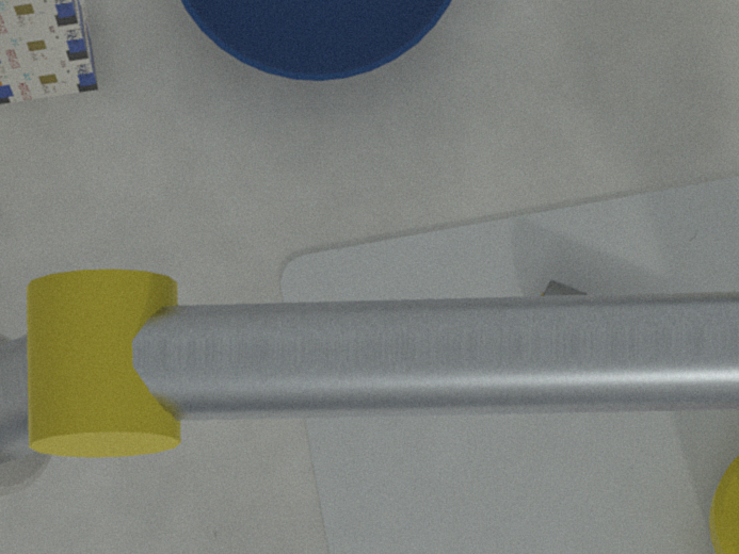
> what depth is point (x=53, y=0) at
about 1.63 metres
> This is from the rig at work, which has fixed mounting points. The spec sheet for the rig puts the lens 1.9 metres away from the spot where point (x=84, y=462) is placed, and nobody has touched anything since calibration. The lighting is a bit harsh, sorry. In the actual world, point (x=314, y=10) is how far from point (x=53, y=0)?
about 0.2 metres
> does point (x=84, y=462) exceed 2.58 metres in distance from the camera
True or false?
false
